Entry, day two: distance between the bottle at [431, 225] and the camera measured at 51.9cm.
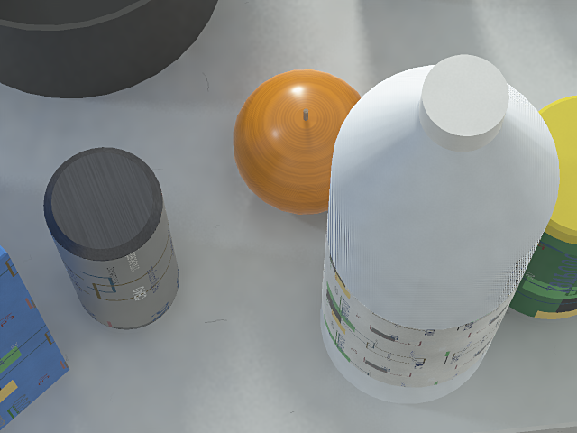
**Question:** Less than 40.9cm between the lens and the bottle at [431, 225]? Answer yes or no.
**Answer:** no

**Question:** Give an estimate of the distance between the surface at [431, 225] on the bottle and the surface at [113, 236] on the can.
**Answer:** 14.7cm

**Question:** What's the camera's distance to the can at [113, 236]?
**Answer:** 62.2cm

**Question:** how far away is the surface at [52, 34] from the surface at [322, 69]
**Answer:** 13cm

